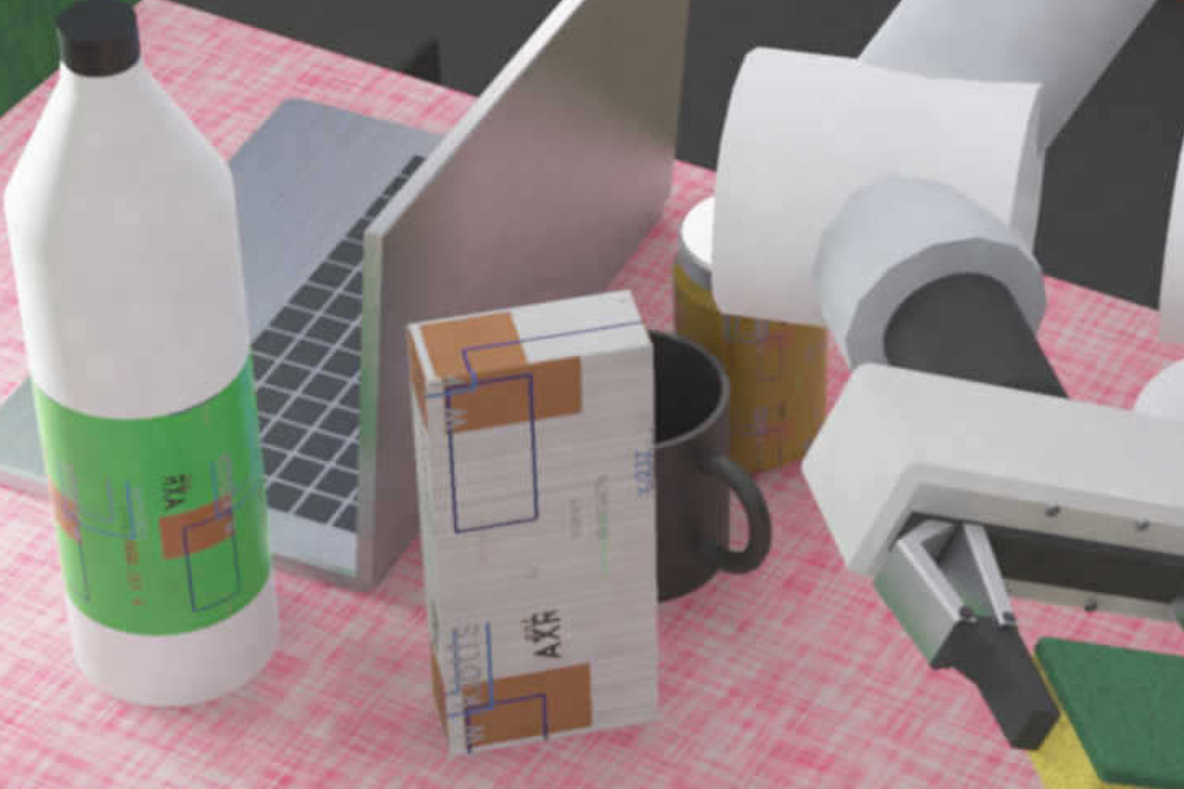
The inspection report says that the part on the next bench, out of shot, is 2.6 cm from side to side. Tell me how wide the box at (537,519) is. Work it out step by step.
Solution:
Depth ~ 148.6 cm
Edge pixels: (422, 531), (655, 515)
Size in the image = sqrt((655 - 422)**2 + (531 - 515)**2) = 234 px
Focal length ~ 3770 px
Physical size = depth * size in the image / focal length = 148.6 * 234 / 3770 = 9.2 cm
